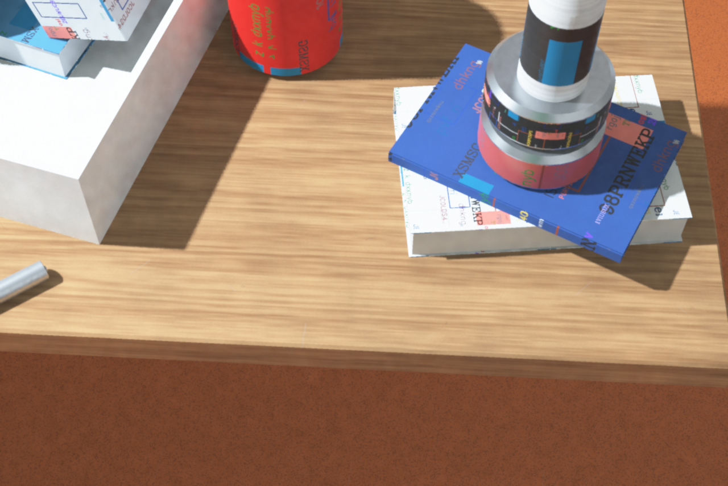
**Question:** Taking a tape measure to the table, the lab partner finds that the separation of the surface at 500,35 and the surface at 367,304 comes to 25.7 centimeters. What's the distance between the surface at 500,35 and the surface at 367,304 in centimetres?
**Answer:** I get 25.7 centimeters.

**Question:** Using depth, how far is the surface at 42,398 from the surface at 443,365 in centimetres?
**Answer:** I get 75.6 centimeters.

